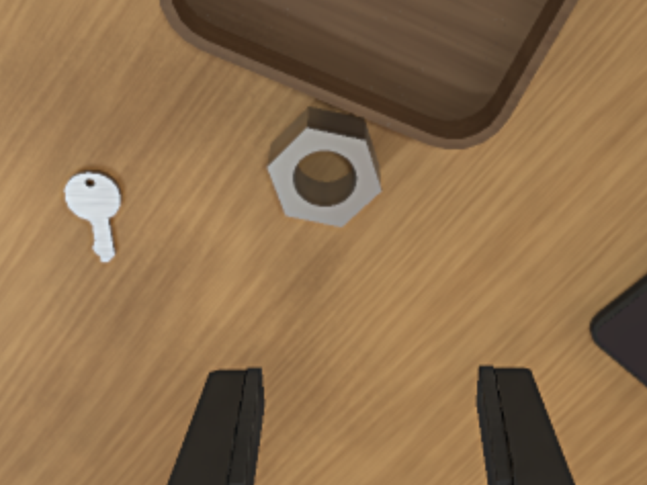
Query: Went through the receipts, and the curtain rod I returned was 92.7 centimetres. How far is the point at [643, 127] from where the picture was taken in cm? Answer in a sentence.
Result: Seen from the camera, the point at [643, 127] lies at a depth of 35.6 centimetres.
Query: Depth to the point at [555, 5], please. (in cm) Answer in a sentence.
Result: The depth of the point at [555, 5] is 31.6 centimetres.
